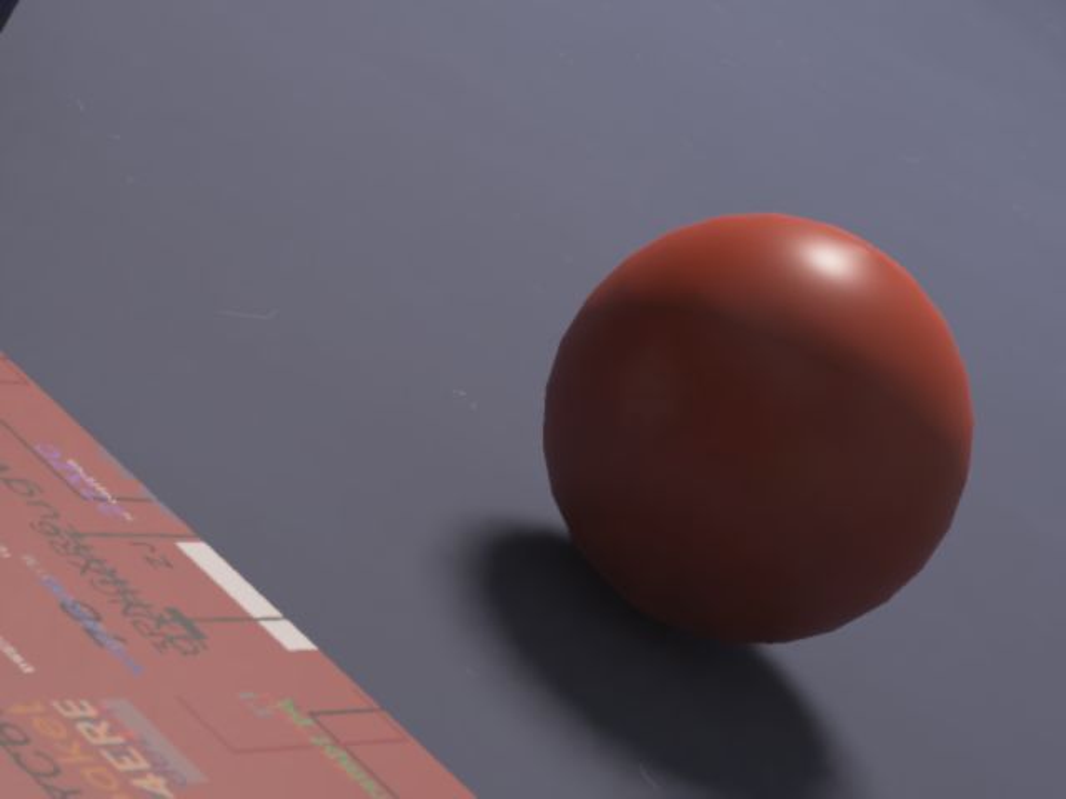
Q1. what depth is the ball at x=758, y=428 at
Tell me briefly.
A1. It's roughly 444 mm from the lens.

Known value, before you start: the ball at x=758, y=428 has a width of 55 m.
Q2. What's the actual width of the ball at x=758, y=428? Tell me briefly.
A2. 55 m can't be right. It looks like about 55 mm.

